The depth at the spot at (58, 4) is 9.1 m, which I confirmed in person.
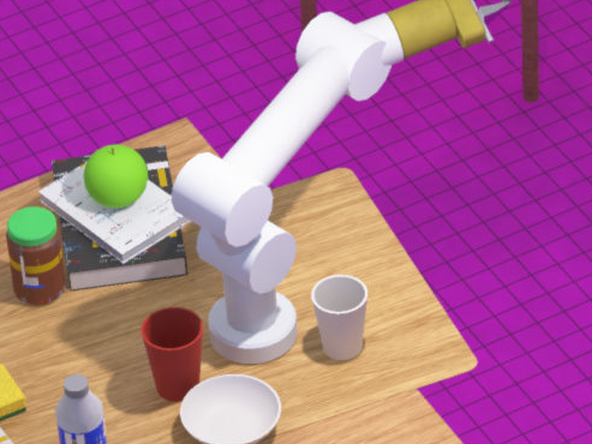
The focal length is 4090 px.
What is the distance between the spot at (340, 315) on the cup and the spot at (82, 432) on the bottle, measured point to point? 0.47 m
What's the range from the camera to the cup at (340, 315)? 6.51 m
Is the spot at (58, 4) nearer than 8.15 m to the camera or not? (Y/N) N
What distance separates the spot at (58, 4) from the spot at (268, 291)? 2.7 m
